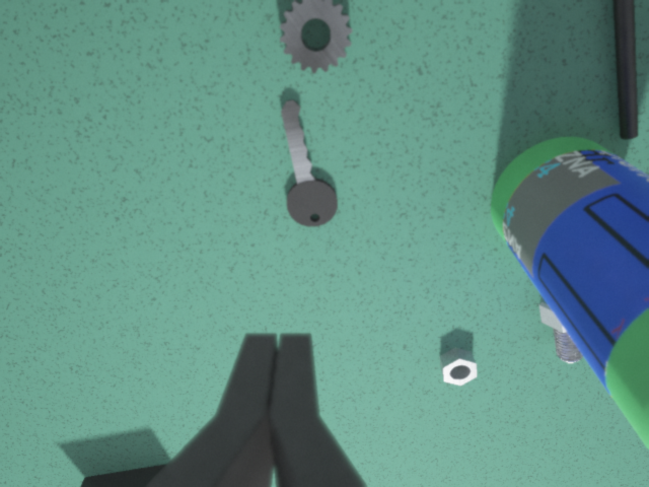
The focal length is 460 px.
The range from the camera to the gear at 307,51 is 5.9 inches.
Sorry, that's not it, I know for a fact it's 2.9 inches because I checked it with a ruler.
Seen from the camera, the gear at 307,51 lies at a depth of 2.9 inches.
